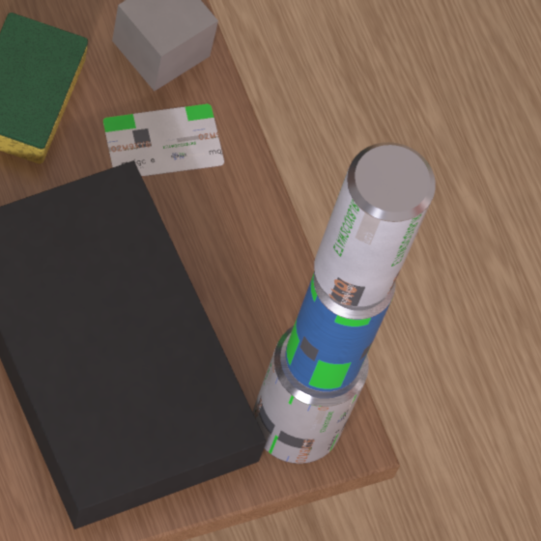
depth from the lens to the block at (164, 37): 1.94 m
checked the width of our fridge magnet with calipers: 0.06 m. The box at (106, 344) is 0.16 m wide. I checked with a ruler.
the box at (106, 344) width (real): 0.16 m
